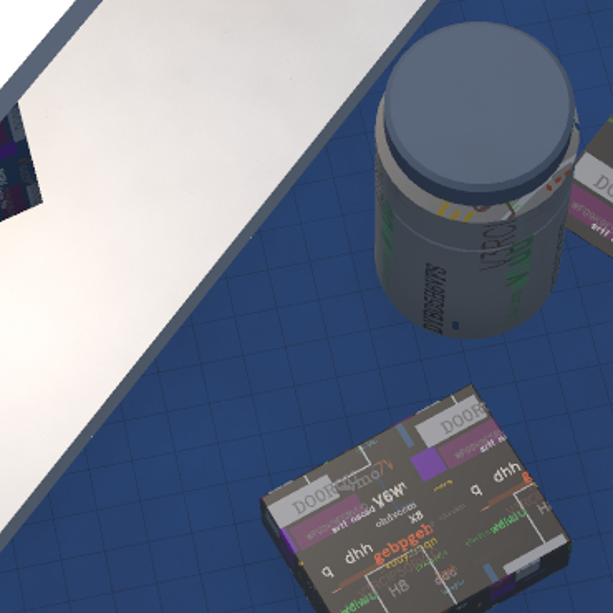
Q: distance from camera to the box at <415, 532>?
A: I'd estimate 39.2 inches.
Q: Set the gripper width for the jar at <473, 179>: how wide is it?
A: Probably around 2.6 inches.
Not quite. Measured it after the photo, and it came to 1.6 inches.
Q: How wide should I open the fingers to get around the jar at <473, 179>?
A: 1.6 inches
